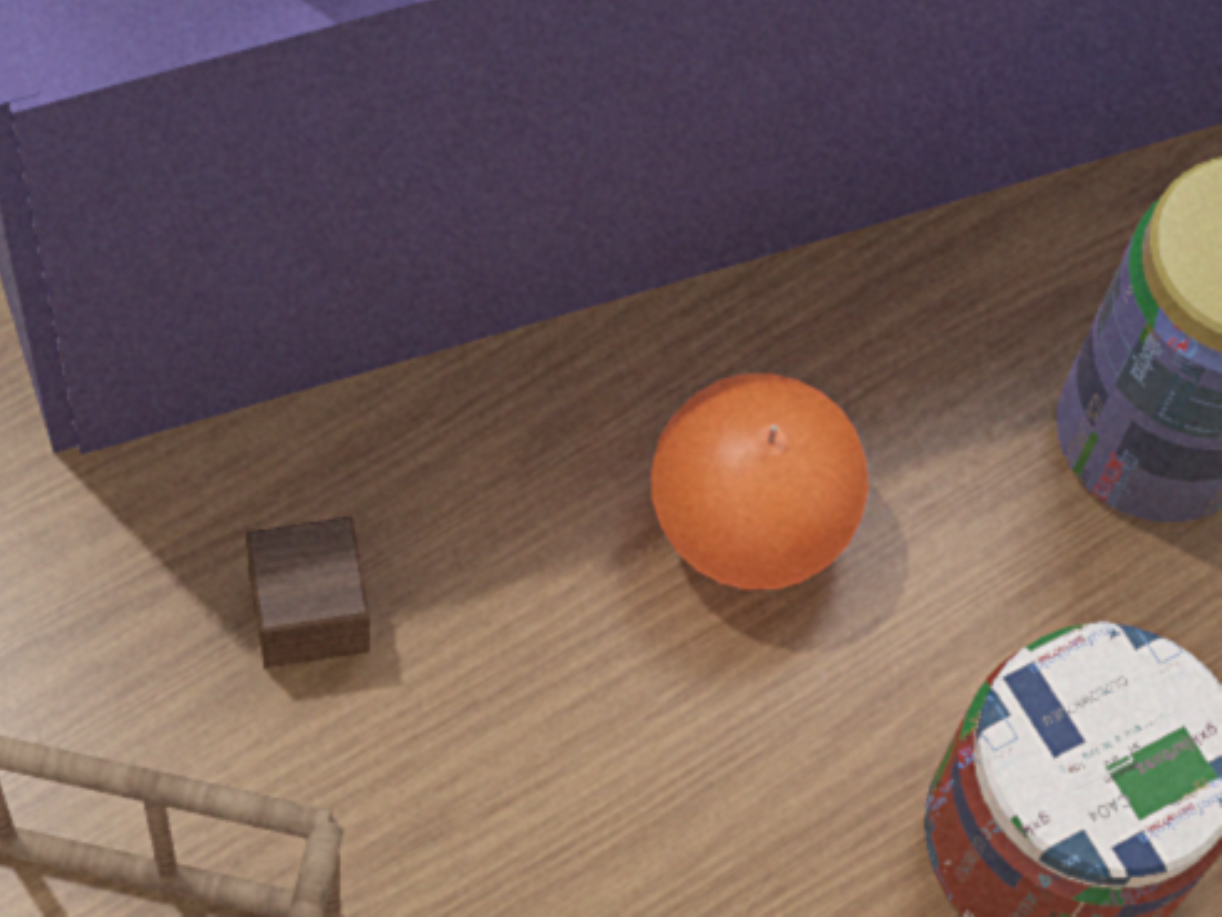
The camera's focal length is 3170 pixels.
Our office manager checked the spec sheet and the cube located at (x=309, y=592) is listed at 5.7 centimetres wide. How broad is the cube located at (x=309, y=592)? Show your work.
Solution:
True span = 5.7 cm, as given
No estimate is needed, so the answer is 5.7 cm.
